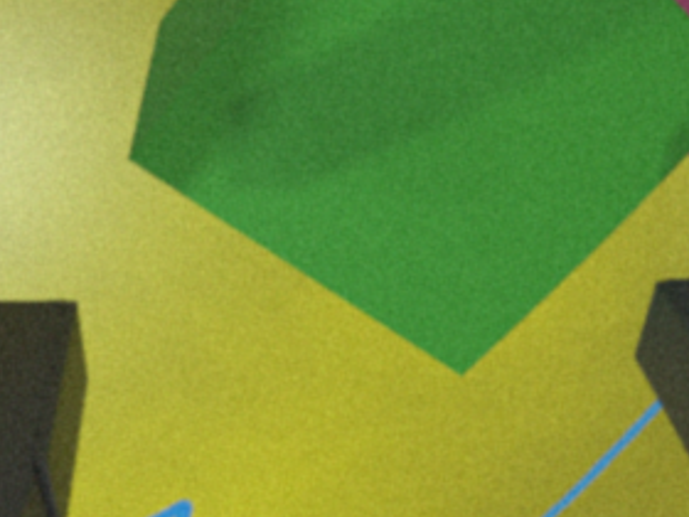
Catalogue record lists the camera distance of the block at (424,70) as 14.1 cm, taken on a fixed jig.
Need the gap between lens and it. 14.1 cm.
